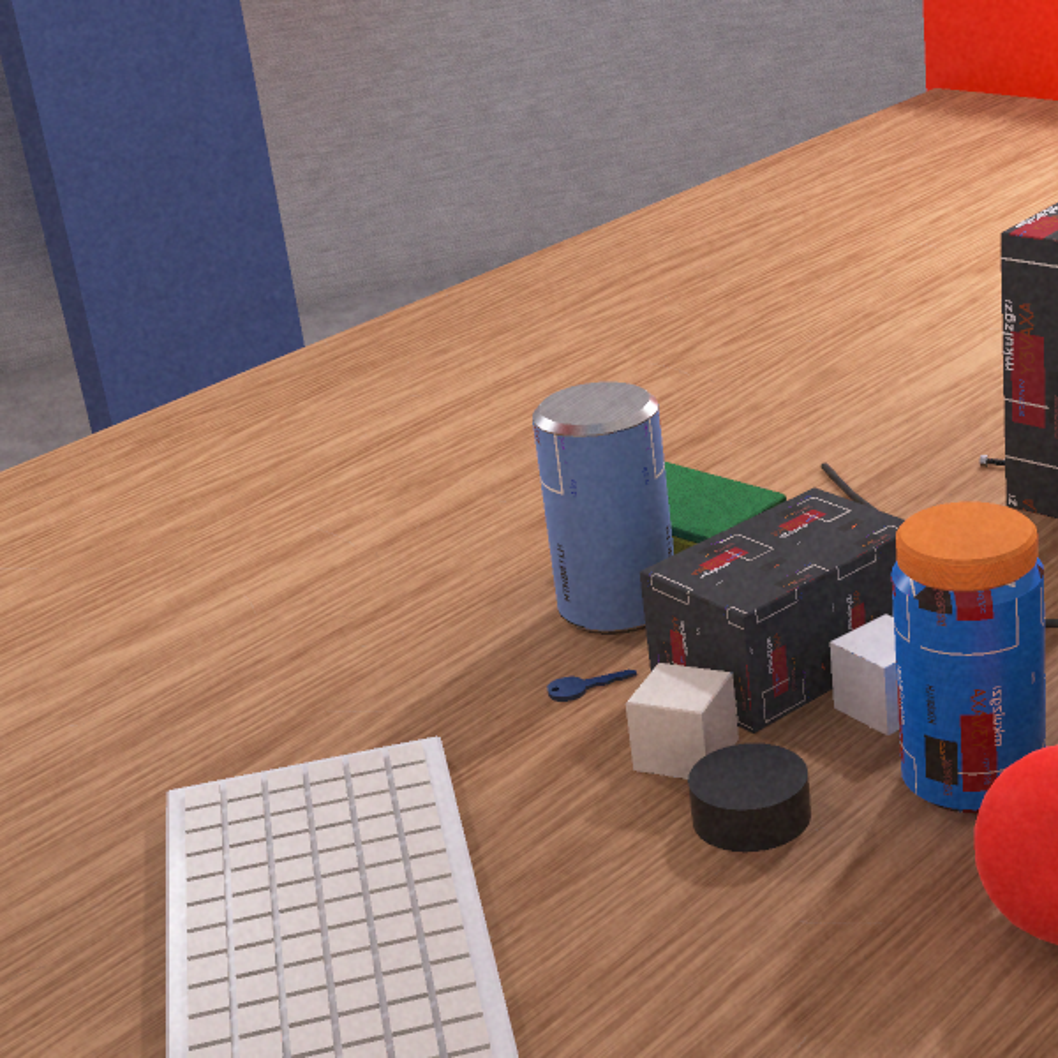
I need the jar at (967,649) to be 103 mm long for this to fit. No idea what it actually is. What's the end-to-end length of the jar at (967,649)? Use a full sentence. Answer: The overall length of the jar at (967,649) works out to 136 mm.
